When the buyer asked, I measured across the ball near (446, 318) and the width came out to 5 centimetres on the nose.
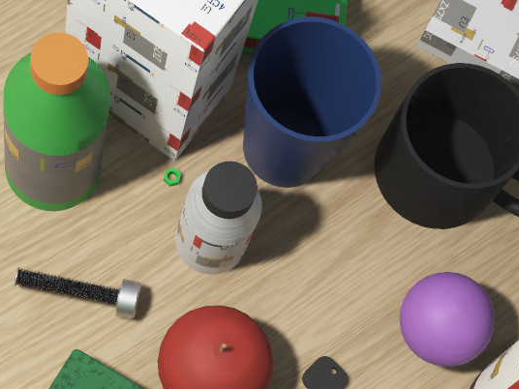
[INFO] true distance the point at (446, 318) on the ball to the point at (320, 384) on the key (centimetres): 8
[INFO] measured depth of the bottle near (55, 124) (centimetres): 81
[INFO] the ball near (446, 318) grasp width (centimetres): 5
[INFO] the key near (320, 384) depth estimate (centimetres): 90
